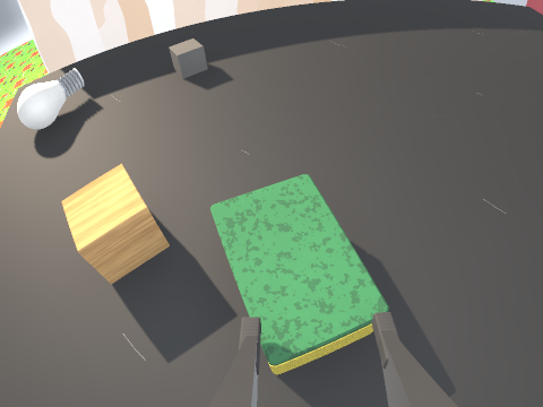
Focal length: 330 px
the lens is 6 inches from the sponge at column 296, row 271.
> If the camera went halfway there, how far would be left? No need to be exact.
3 inches
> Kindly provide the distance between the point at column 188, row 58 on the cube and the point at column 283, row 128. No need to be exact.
5 inches
